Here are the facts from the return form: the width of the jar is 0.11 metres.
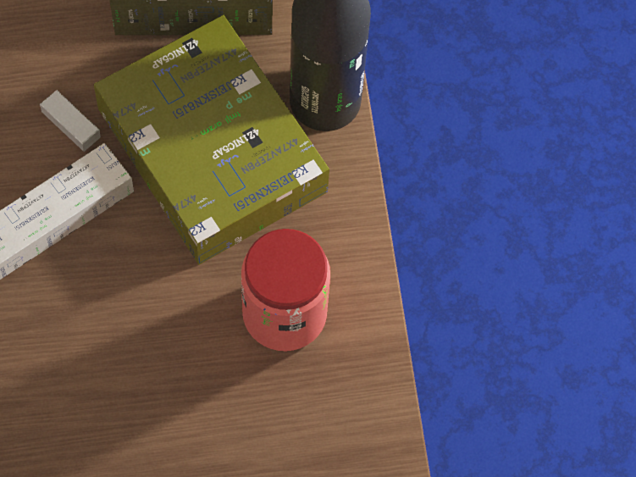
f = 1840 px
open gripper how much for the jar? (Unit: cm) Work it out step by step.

True size = 11.0 cm (from the question)
No estimate is needed, so the answer is 11.0 cm.
